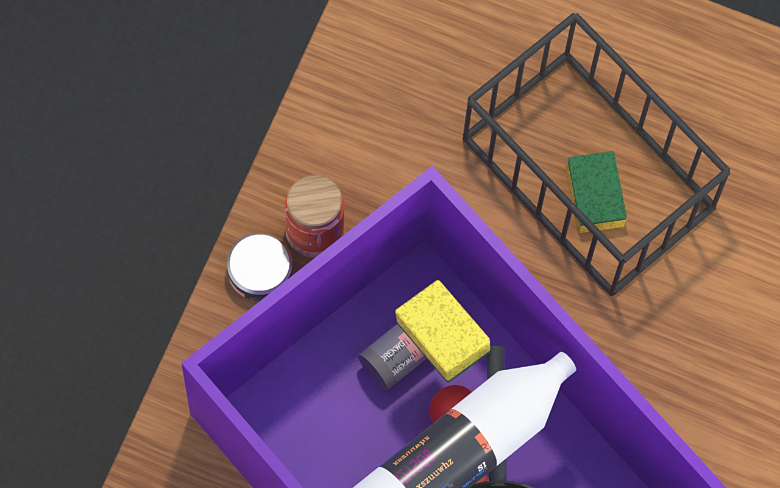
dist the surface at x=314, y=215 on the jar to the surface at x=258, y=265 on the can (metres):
0.12
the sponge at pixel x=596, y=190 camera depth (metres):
3.38
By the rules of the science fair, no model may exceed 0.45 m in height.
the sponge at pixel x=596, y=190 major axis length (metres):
0.1
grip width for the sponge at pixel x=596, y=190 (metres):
0.07
